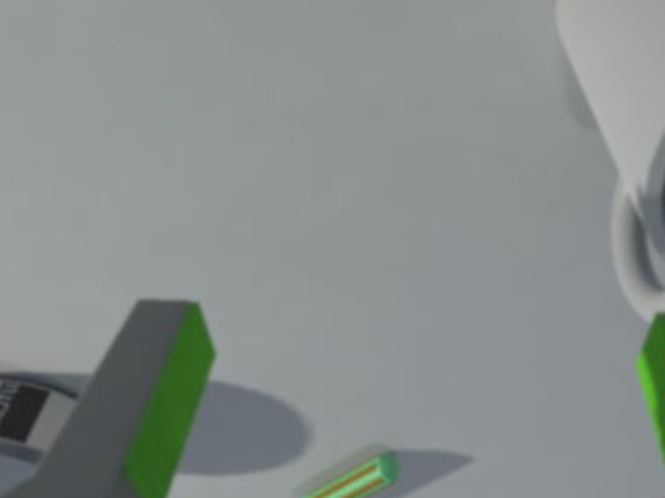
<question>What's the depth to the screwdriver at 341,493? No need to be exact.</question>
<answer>13 in</answer>
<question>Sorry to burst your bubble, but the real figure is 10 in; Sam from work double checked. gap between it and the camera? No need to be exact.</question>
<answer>10 in</answer>
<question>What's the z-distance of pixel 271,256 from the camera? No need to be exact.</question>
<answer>7 in</answer>
